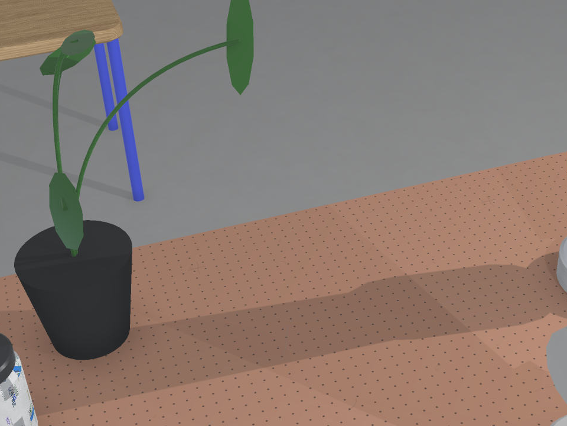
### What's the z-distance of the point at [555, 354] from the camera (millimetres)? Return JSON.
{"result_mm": 707}

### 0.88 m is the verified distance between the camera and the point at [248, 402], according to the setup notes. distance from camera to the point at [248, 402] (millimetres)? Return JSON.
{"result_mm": 880}

